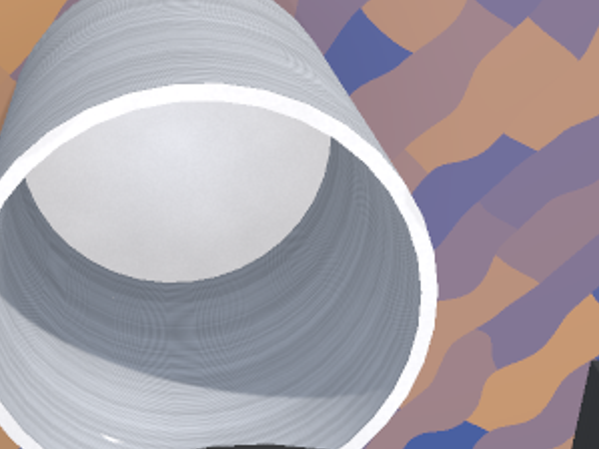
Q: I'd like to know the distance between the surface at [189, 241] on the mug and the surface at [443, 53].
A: 8.3 centimeters
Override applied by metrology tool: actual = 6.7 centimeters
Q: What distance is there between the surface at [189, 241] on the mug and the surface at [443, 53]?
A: 6.7 centimeters
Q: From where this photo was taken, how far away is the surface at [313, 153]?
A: 23.4 centimeters
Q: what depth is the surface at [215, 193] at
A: 23.4 centimeters
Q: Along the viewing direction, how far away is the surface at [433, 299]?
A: 16.3 centimeters
